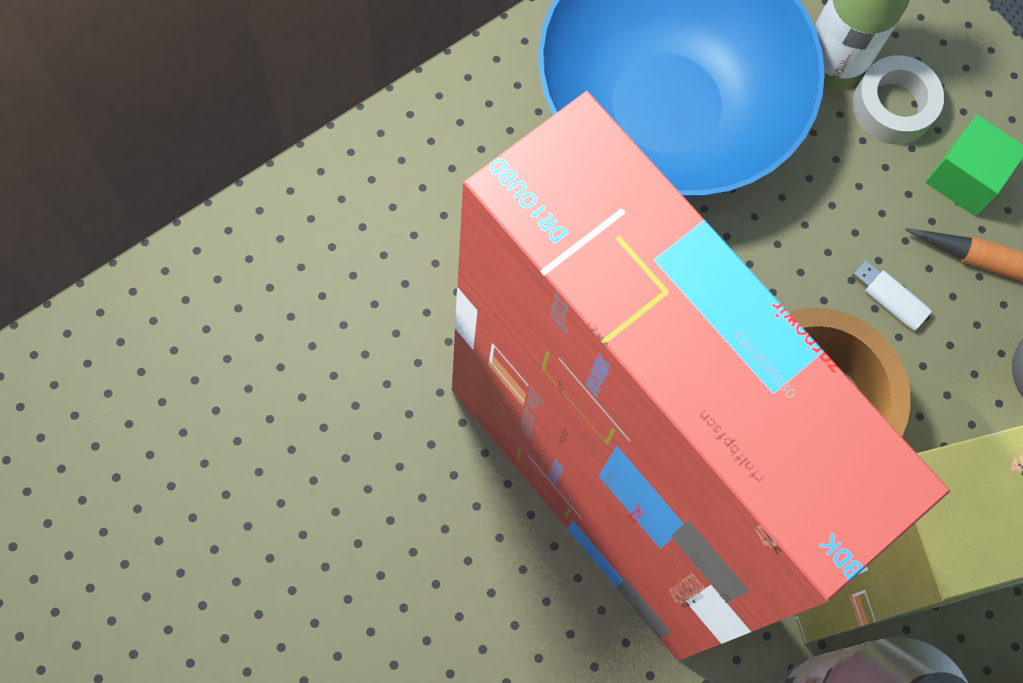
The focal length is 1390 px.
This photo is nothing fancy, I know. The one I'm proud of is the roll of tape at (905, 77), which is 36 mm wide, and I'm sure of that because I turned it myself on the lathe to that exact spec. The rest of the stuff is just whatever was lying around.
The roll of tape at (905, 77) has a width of 36 mm.
